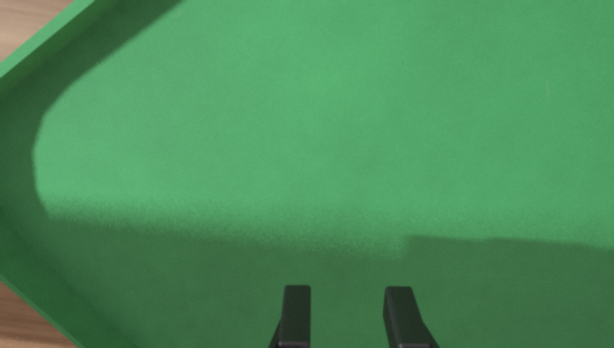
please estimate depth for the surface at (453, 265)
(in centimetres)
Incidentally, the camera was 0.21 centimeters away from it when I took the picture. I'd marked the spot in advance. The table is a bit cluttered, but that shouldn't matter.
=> It looks closer to 15 centimeters, so I'd double-check that 0.21 centimeters.
